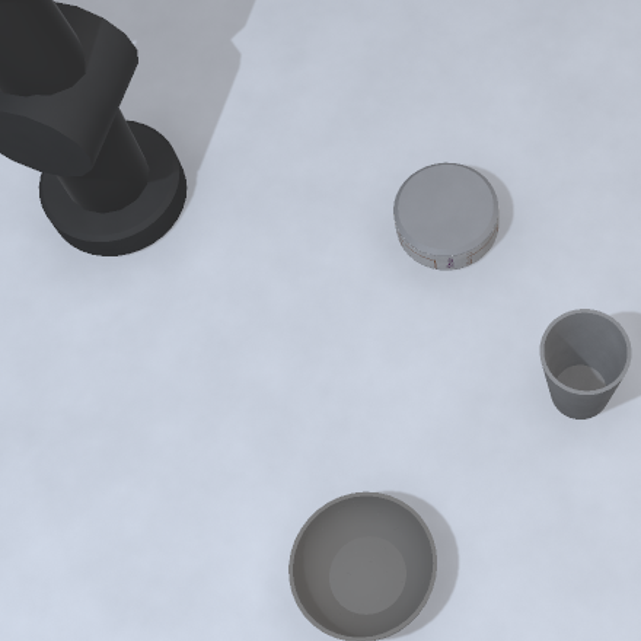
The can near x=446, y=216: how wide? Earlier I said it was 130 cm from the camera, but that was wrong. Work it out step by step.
Depth ≈ 103.3 cm
Opposite edges: (394, 217), (497, 217)
Size in pixels = 497 - 394 = 103 px
Focal length ≈ 1290 px
Real size = depth * size in pixels / focal length = 103.3 * 103 / 1290 = 8.2 cm
